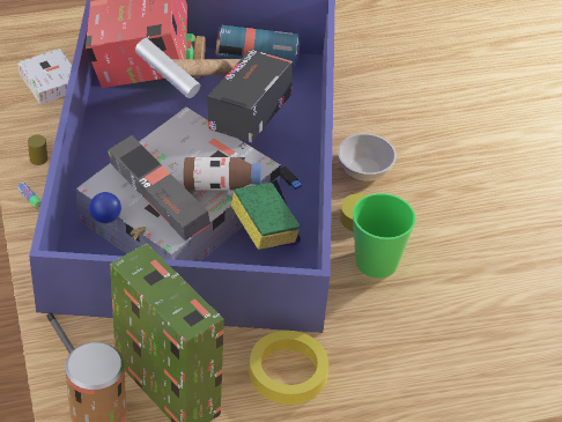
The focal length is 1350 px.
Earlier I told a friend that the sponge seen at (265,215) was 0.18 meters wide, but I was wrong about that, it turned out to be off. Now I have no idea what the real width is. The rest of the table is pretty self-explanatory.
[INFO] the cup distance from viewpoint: 1.94 meters
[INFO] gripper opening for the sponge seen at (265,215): 0.07 meters
